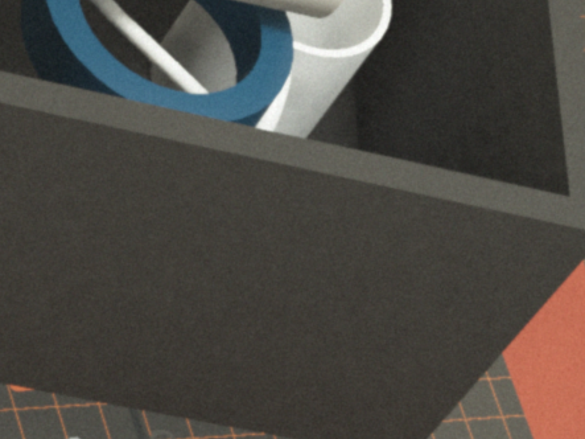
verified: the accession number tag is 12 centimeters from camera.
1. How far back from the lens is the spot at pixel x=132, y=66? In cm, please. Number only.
163
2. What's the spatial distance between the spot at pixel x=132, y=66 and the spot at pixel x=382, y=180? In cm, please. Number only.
23
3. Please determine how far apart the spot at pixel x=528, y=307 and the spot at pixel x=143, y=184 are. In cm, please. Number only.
17
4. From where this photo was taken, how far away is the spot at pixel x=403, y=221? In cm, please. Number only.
144
